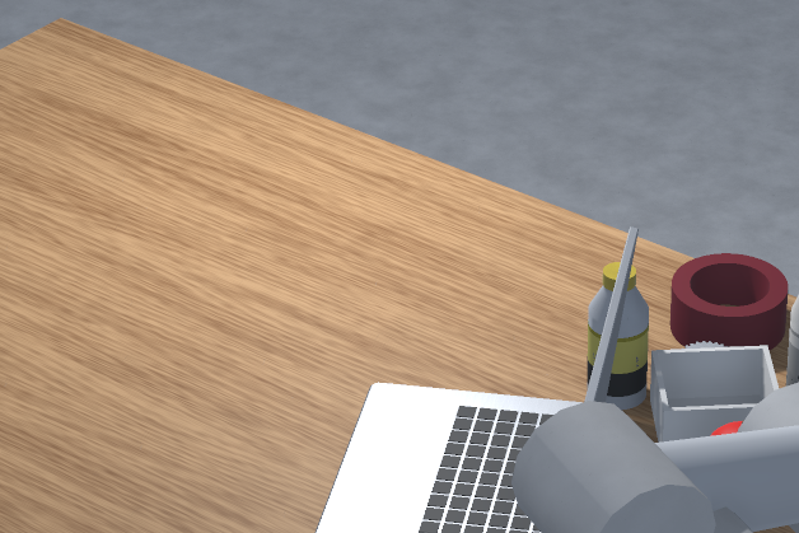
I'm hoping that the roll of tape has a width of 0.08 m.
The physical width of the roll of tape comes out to 0.11 m.
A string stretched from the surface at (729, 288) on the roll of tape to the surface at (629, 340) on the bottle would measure 0.21 m.
